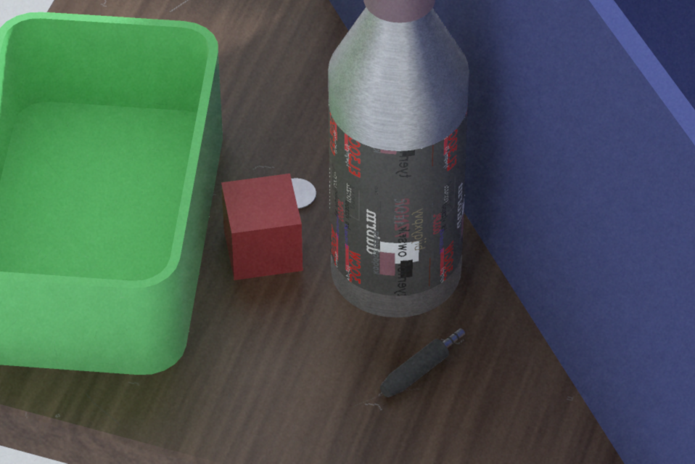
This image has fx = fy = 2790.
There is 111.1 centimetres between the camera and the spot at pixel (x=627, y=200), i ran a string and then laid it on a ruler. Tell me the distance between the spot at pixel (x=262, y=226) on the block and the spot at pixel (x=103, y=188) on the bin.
9.7 centimetres
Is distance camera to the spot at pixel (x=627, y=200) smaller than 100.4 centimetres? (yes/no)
No
